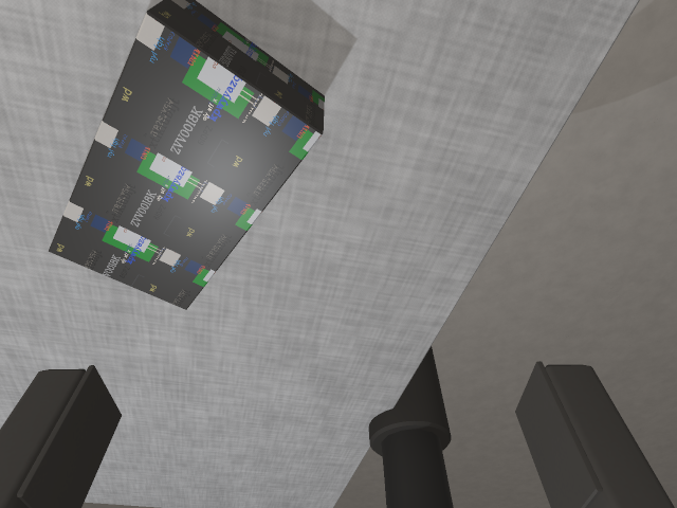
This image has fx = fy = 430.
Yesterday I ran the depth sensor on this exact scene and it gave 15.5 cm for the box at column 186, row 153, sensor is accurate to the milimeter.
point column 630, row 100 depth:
85.4 cm
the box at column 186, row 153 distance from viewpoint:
15.5 cm
